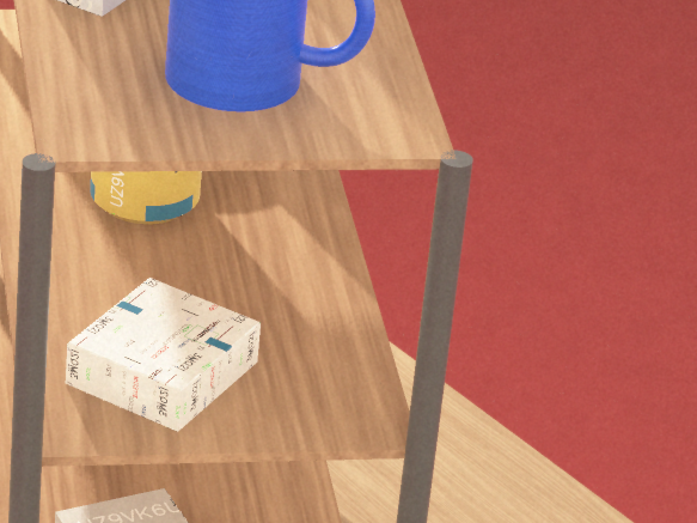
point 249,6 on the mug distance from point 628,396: 7.7 ft
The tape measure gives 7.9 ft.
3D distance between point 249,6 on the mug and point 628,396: 7.9 ft
